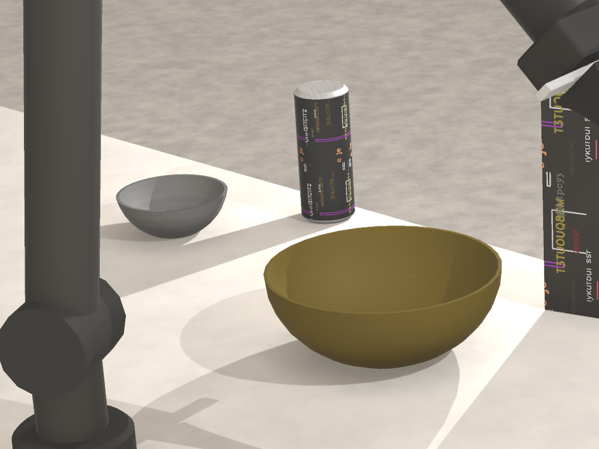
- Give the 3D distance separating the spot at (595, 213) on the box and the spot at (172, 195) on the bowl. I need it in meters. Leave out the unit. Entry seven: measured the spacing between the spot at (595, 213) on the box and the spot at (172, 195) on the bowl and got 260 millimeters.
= 0.26
